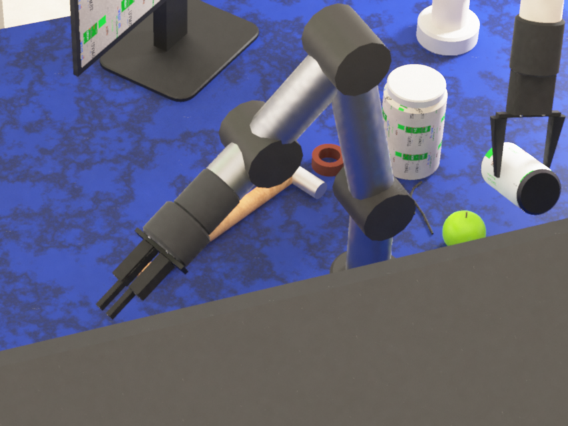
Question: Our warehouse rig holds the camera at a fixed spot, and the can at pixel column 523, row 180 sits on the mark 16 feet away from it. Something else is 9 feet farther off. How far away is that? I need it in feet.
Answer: 25 feet

